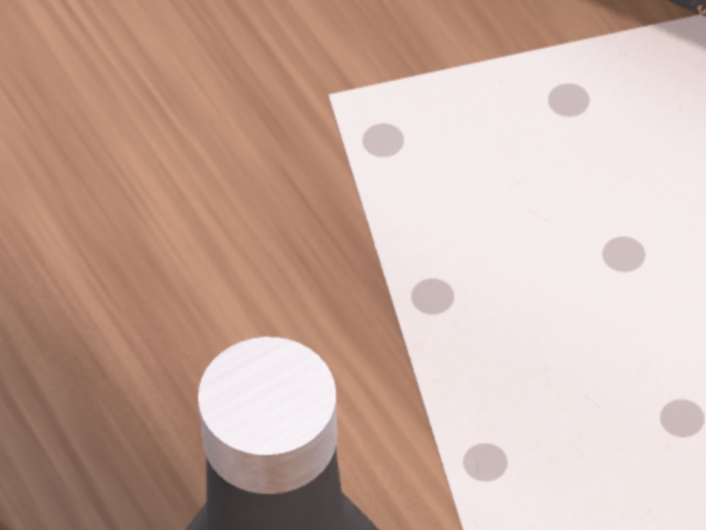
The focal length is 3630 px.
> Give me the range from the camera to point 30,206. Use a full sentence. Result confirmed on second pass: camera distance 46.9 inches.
Point 30,206 sits 46.9 inches from the camera.
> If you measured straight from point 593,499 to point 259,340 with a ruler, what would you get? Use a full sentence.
The Euclidean distance from point 593,499 to point 259,340 measures 11.1 inches.
